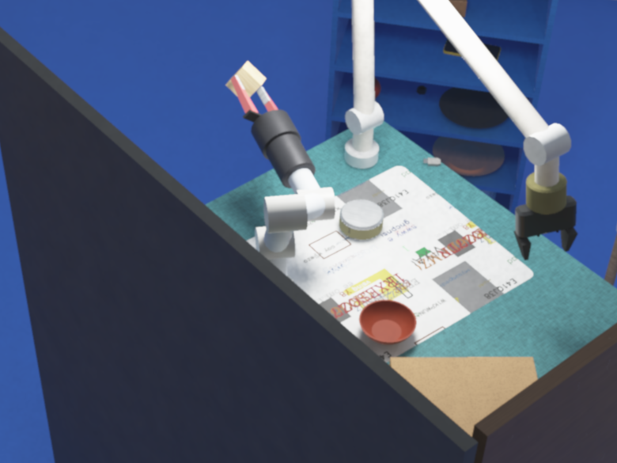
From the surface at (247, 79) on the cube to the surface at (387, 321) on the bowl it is 0.54 m.
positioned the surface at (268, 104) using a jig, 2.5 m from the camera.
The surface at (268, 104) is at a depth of 2.5 m.
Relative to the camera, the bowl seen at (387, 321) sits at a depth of 2.31 m.
